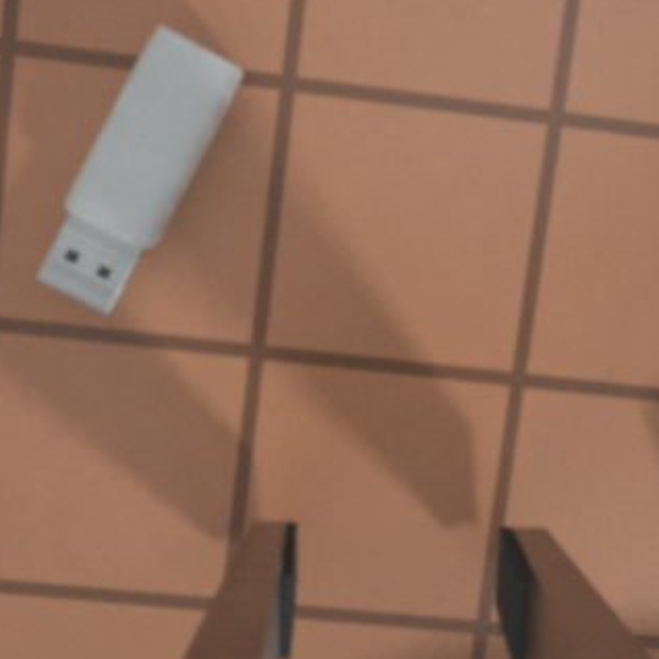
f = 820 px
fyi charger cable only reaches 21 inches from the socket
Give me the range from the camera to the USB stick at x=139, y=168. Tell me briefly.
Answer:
Depth: 4.7 inches.
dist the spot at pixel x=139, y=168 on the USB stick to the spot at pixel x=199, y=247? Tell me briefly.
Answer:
Straight line: 0.7 inches.
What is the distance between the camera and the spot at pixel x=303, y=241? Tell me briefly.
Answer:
Around 5.2 inches.
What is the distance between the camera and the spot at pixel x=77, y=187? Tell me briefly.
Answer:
About 4.7 inches from the camera.
